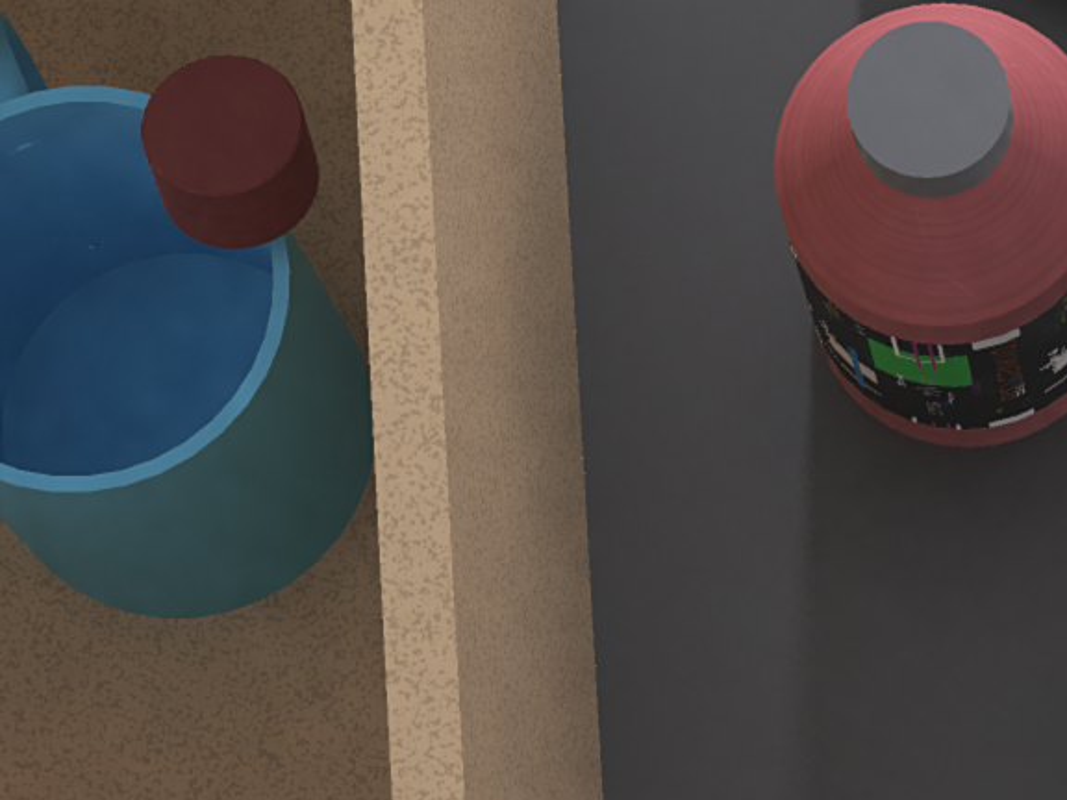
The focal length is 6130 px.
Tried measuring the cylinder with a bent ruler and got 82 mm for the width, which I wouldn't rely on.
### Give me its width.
29 mm

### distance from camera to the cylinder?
1122 mm

